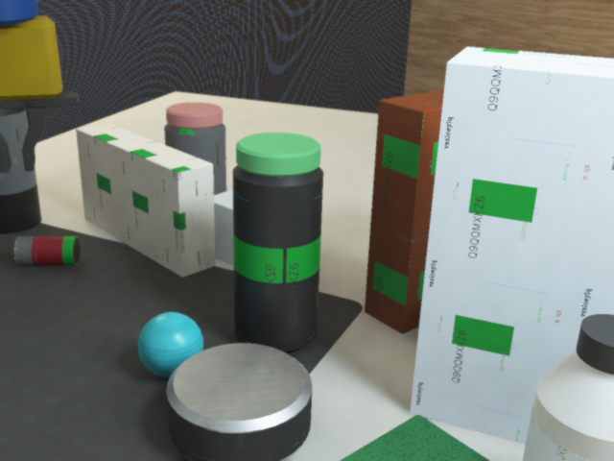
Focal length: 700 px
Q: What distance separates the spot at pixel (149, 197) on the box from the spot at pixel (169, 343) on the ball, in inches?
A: 7.8 inches
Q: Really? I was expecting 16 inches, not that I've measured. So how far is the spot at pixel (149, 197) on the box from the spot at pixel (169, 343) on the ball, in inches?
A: 7.8 inches
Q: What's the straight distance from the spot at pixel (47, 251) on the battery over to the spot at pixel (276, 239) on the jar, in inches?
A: 9.9 inches
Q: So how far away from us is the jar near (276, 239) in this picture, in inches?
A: 17.9 inches
